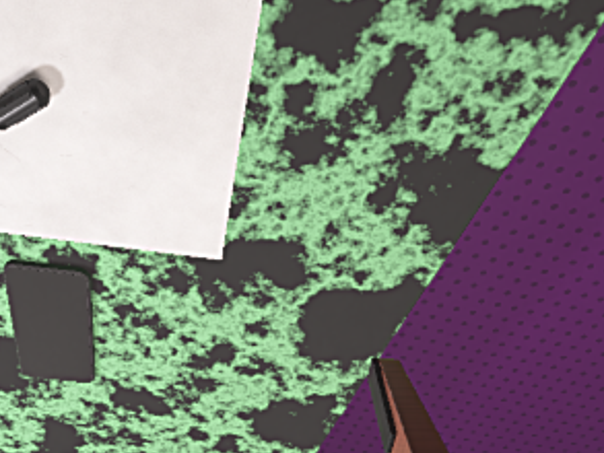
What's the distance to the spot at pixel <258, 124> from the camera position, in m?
0.38

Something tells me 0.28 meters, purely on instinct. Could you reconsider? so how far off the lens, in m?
0.38

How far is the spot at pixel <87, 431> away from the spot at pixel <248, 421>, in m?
0.17

